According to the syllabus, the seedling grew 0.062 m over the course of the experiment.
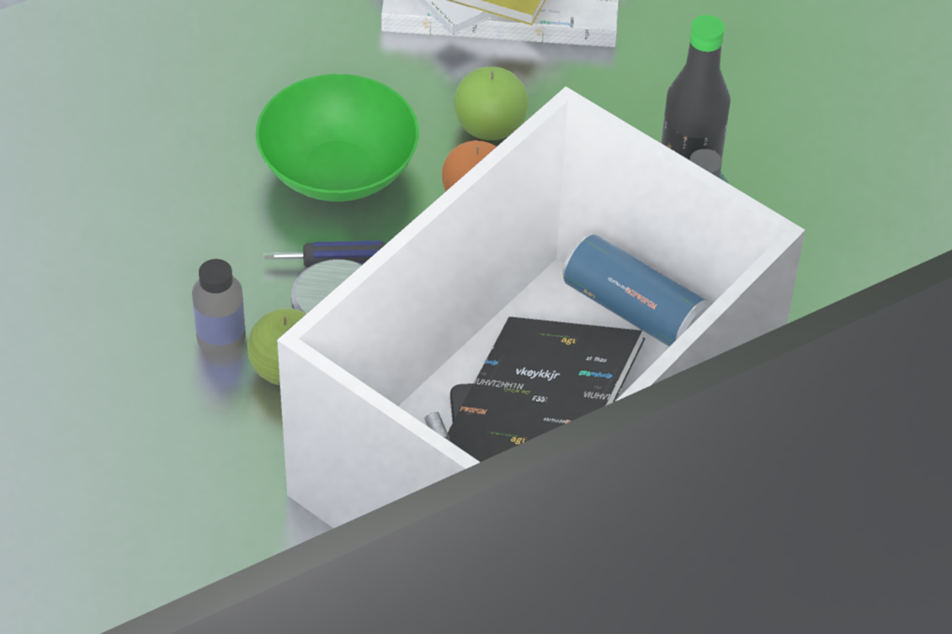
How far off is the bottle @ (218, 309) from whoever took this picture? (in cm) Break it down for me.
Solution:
Actual span ≈ 4.4 cm
Opposite edges: (194, 309), (242, 304)
Span in the image = √((242 − 194)² + (309 − 304)²) = 48 px
Focal length ≈ 2500 px
Distance = focal length × actual span / span in the image = 2500 × 4.4 / 48 = 229.2 cm
